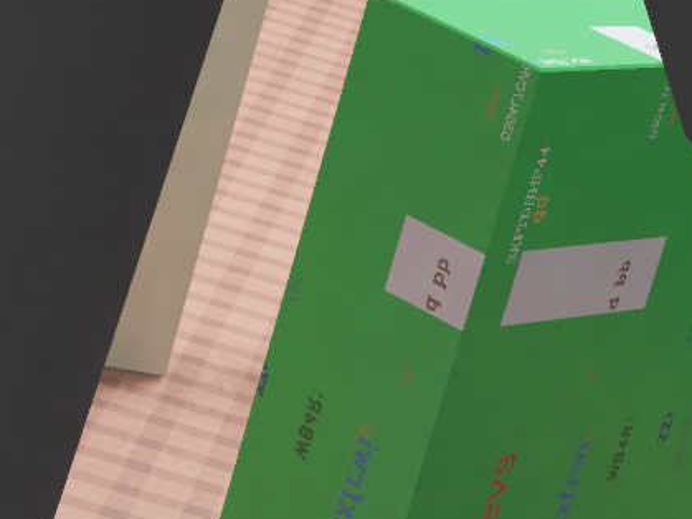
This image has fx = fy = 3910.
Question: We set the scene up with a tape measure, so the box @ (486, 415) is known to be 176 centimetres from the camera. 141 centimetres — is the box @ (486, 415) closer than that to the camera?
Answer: No.

